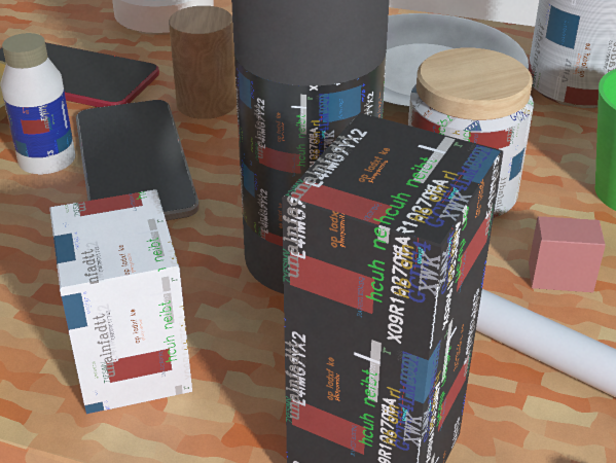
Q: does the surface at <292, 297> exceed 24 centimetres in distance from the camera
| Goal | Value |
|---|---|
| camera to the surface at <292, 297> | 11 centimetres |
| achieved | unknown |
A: Yes.
